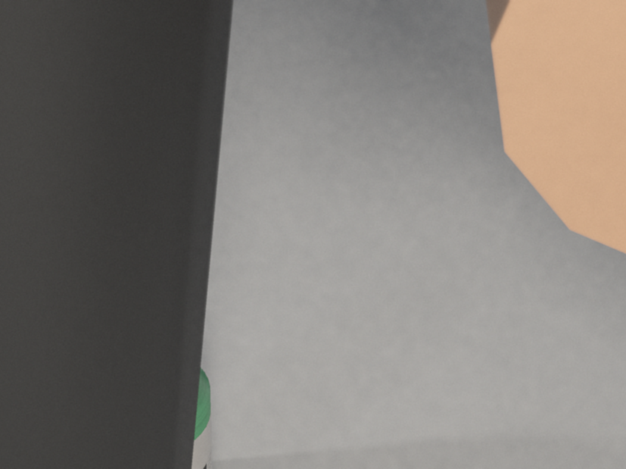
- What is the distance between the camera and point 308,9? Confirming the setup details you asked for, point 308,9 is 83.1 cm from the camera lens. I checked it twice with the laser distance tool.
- 83.1 cm.
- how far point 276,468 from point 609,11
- 41.4 cm.
